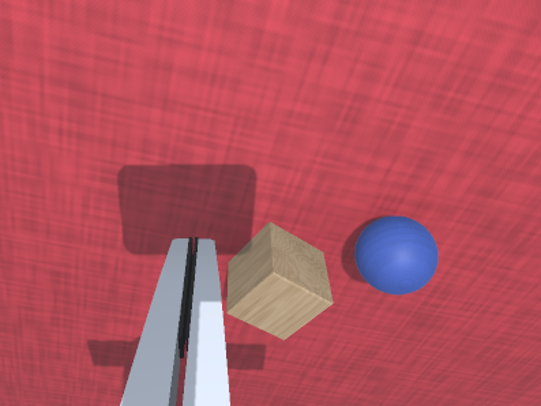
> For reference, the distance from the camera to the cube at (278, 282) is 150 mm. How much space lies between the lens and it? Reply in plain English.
It's 150 mm.
